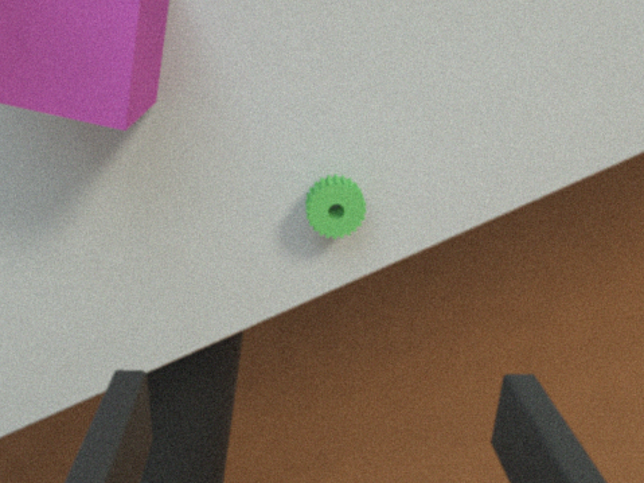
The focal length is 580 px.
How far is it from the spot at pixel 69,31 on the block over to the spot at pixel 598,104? around 224 mm
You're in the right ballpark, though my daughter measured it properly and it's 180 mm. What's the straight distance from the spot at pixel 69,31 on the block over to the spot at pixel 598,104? 180 mm
